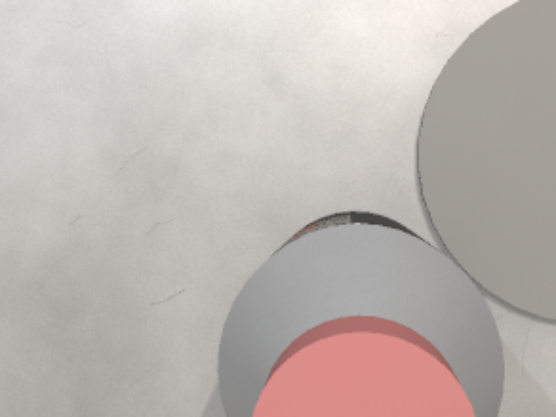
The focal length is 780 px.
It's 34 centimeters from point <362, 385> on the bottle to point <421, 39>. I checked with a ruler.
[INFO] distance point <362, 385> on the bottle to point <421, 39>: 34 centimeters.
